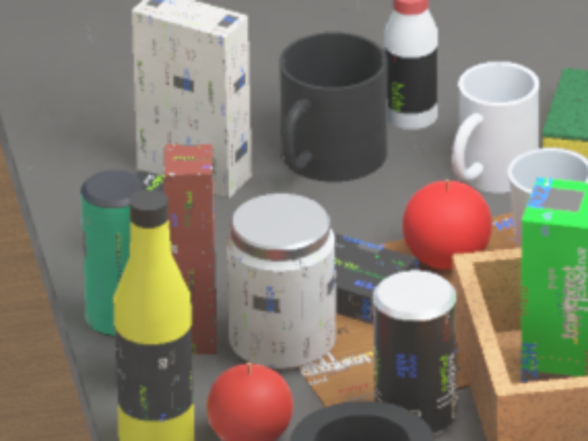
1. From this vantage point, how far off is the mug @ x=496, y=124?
5.36 m.
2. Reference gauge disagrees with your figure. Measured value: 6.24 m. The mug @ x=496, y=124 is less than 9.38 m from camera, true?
Yes.
